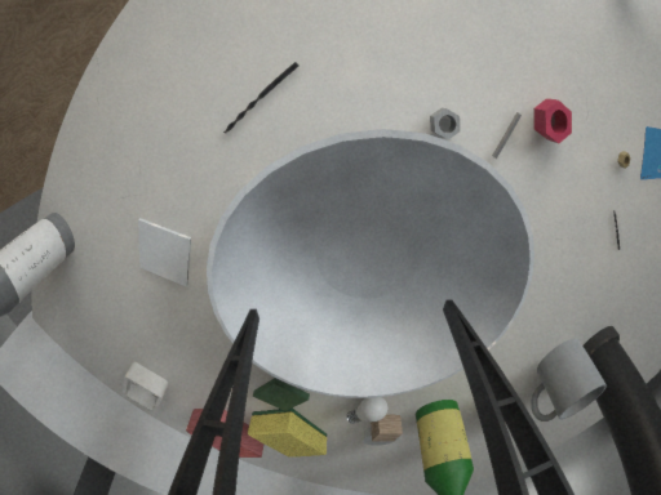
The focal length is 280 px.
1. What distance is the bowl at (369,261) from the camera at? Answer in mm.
about 190 mm
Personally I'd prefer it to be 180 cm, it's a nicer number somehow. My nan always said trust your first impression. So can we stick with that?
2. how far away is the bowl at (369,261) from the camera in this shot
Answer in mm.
about 190 mm
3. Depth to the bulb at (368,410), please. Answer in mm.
about 266 mm
